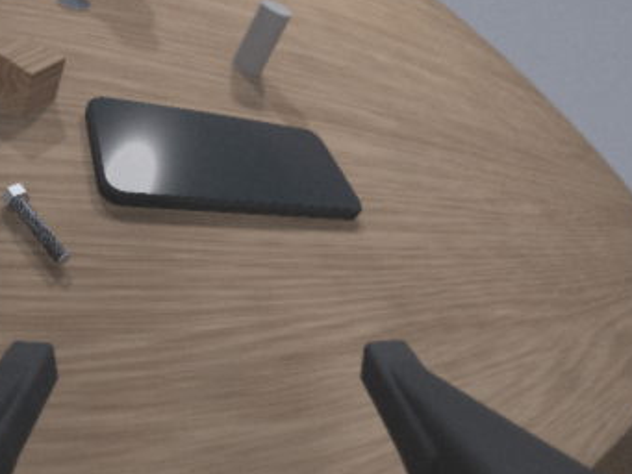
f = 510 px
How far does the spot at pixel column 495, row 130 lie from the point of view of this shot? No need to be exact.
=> 57cm
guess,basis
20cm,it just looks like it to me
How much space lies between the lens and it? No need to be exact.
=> 57cm
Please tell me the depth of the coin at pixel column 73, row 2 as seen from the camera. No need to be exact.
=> 29cm
